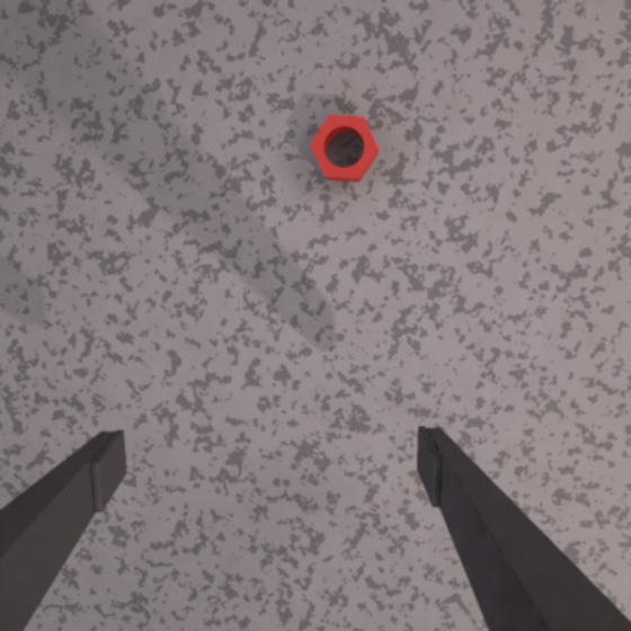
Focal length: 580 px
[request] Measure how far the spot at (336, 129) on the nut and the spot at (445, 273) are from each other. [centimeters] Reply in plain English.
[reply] Roughly 6cm in a straight line.
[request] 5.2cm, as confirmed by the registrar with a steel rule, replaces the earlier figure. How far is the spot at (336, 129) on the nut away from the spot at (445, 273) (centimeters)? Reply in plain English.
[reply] I'll go with the given 5.2cm.
